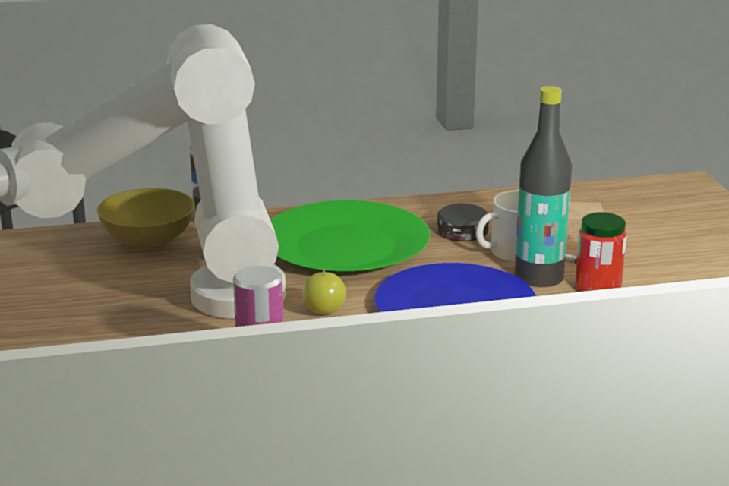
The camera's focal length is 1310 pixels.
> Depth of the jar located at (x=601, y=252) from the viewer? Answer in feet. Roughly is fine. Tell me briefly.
I'd say 6 feet.
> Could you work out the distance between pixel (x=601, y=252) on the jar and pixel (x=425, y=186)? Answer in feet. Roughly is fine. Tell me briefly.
I'd say 7 feet.
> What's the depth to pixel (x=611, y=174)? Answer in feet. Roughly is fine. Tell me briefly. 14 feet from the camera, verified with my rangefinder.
14 feet from the camera.
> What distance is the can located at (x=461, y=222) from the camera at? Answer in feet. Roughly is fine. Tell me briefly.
7 feet.
